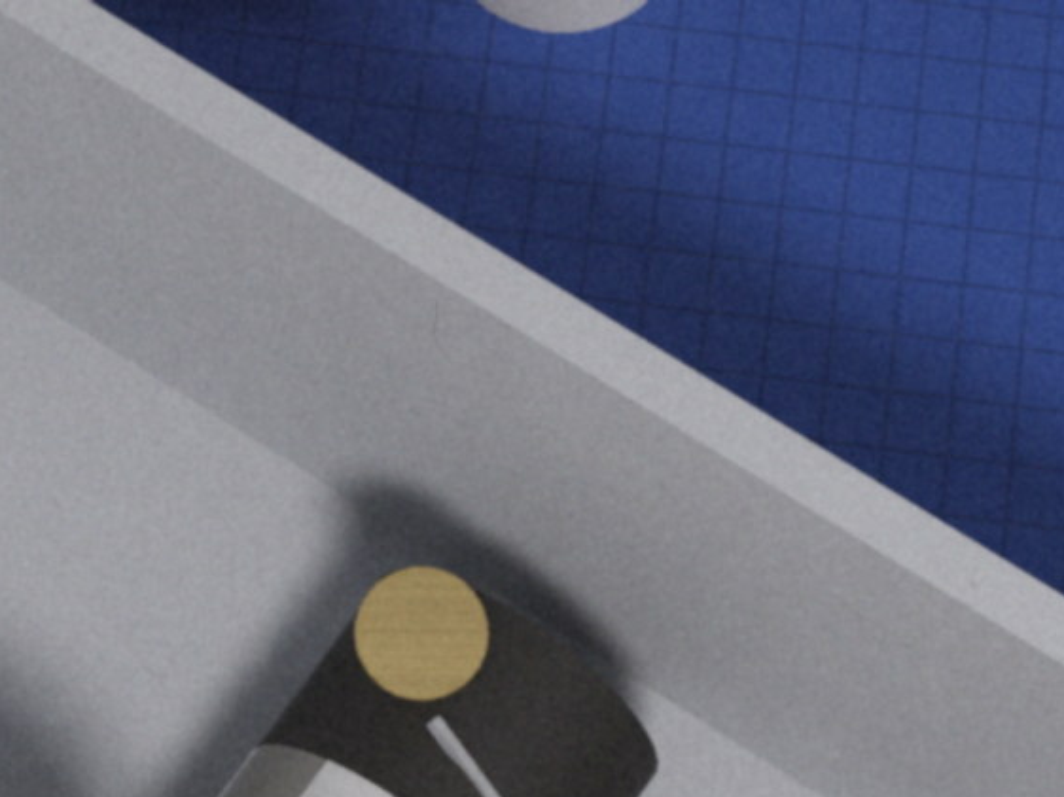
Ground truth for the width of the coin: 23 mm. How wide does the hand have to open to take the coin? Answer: You said it's 23 mm.
